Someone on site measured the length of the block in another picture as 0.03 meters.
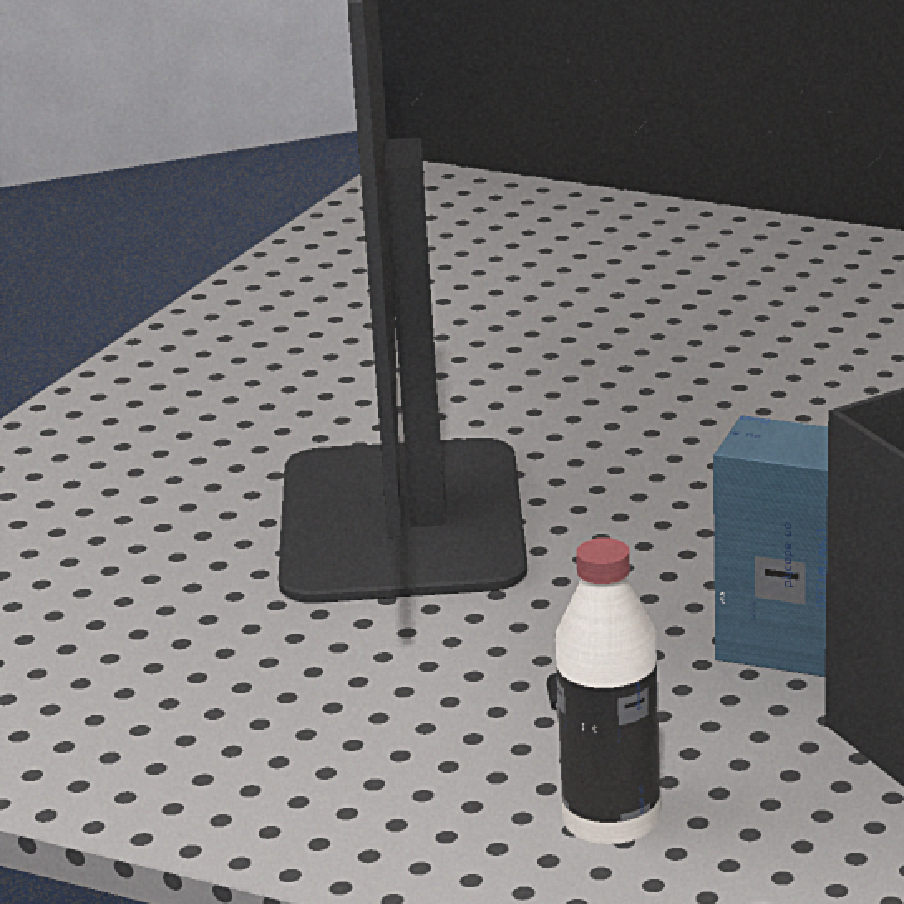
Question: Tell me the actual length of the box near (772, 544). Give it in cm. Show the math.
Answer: Distance ~ 170.2 cm
Opposite edges: (770, 420), (770, 667)
Size in the image = 667 - 420 = 247 px
Focal length ~ 2640 px
Physical size = distance * size in the image / focal length = 170.2 * 247 / 2640 = 15.9 cm
